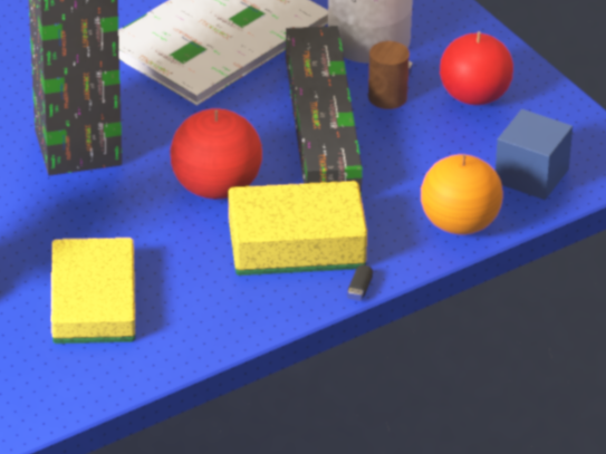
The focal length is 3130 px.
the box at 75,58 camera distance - 264 centimetres
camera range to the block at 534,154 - 267 centimetres
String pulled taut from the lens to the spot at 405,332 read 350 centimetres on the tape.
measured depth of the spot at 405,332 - 350 centimetres
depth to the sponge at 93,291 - 253 centimetres
